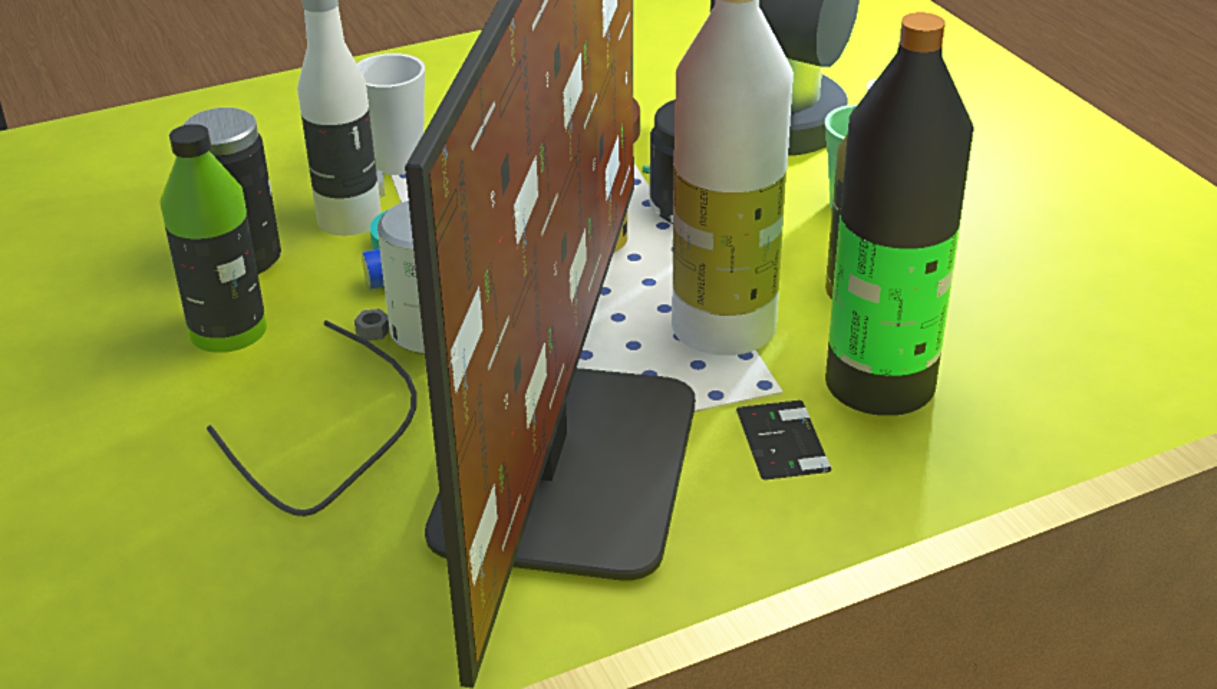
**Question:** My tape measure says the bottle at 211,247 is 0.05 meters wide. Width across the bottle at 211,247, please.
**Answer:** 0.05 meters

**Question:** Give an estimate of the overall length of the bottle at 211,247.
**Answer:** Roughly 0.16 meters

